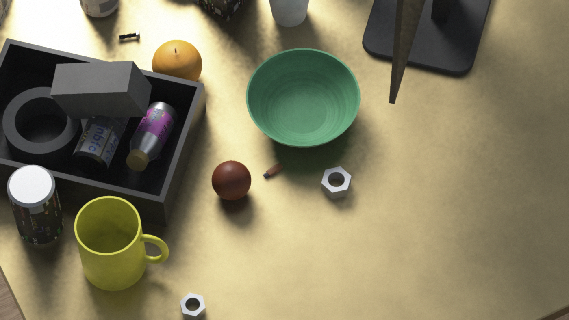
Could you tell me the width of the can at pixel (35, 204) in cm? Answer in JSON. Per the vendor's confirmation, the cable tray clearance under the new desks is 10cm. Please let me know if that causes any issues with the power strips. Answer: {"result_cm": 6}
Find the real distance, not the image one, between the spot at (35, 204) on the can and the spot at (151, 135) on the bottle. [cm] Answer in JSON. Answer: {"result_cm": 21}
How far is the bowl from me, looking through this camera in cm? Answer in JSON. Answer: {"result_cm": 282}
